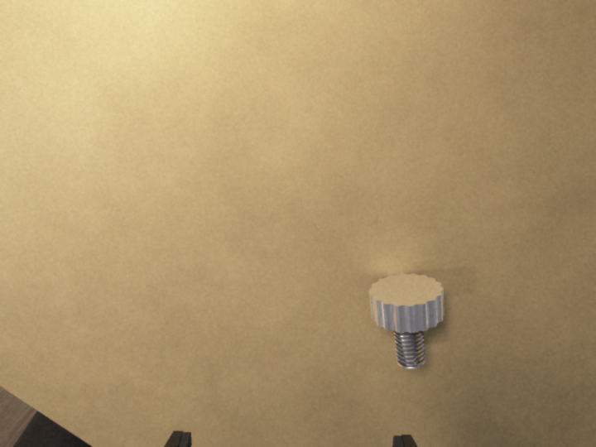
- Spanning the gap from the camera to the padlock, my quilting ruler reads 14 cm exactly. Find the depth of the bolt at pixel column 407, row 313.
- 24.4 cm
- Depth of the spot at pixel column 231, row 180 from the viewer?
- 25.8 cm
